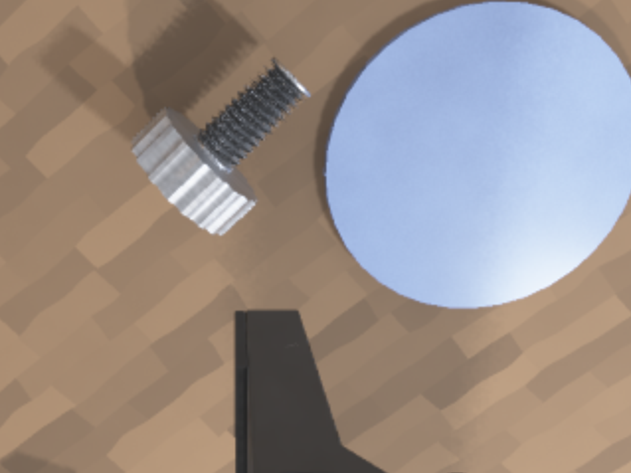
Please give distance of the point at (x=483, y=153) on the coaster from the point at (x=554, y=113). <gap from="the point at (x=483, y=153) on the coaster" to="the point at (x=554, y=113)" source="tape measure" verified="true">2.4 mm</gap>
I think there's been a mix-up: it looks like 2.4 centimetres, not 2.4 mm.
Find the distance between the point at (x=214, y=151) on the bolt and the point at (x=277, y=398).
The distance is about 11.6 centimetres.
